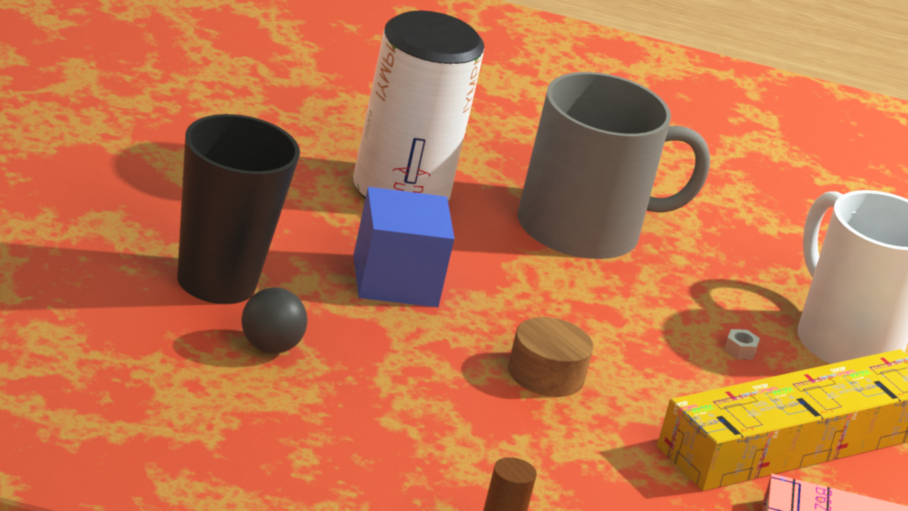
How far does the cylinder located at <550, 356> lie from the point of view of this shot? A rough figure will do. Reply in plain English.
1.9 m, roughly.
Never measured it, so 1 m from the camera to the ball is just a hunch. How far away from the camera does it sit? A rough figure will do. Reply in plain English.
I'd say 1.9 m.
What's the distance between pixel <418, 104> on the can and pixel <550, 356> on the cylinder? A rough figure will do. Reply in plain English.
It comes to 0.2 m.
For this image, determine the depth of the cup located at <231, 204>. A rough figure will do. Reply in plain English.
1.9 m from the camera.
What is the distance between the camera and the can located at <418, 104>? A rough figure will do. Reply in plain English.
Roughly 2.1 m.
